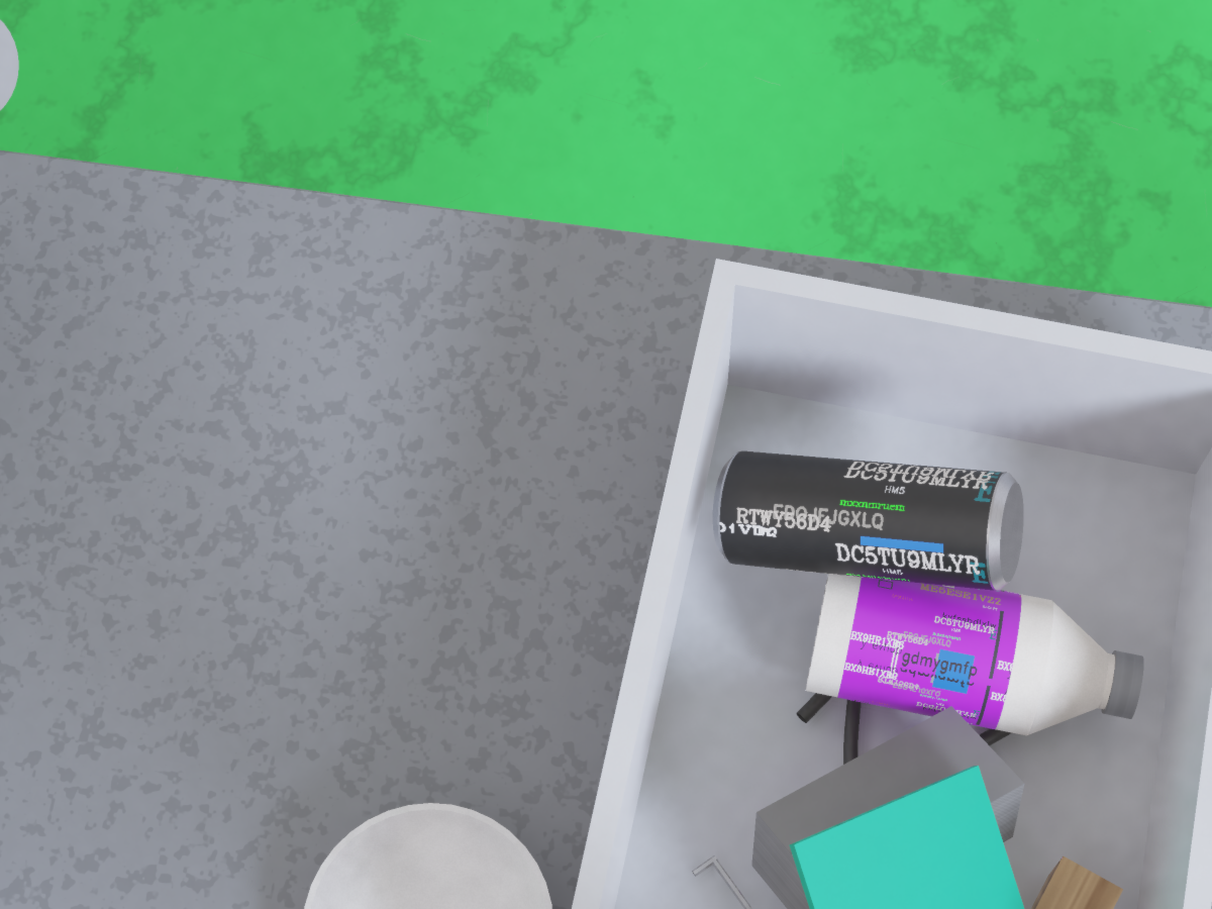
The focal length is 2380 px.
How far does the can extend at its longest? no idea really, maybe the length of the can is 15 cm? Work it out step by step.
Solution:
Depth: about 107.6 cm
Opposite edges: (714, 508), (1023, 533)
Apparent span = sqrt((1023 - 714)^2 + (533 - 508)^2) = 310 px
Real span = depth * apparent span / focal length = 107.6 * 310 / 2380 = 14.0 cm
